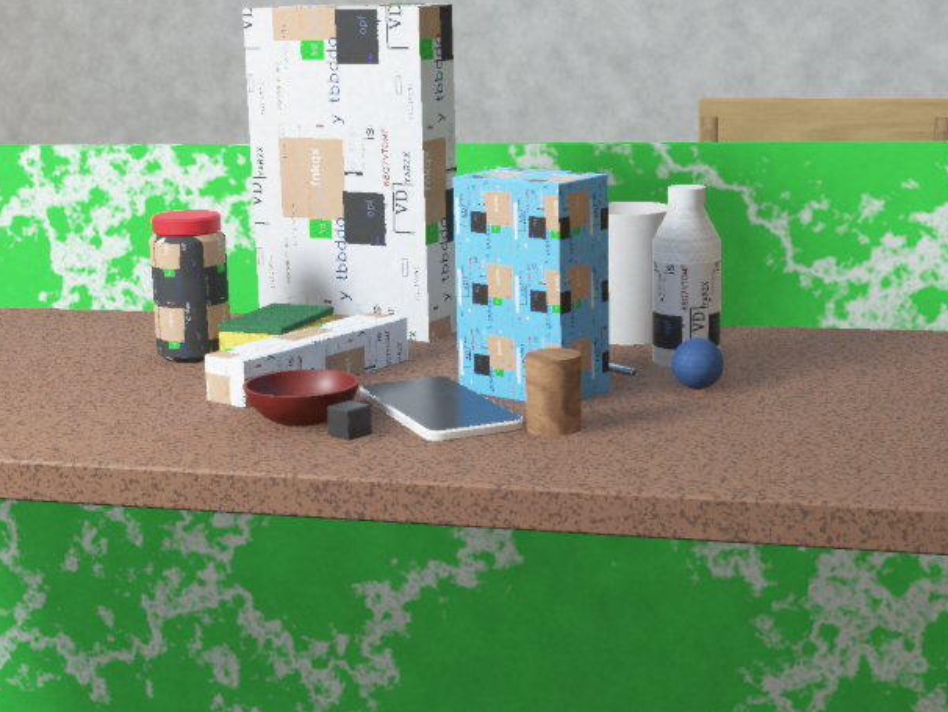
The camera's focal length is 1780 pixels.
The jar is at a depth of 4.9 ft.
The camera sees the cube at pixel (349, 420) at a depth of 4.1 ft.
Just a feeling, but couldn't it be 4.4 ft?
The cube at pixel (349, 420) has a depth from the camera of 4.1 ft.
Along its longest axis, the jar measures 0.4 ft.
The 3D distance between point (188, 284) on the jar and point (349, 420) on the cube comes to 1 ft.
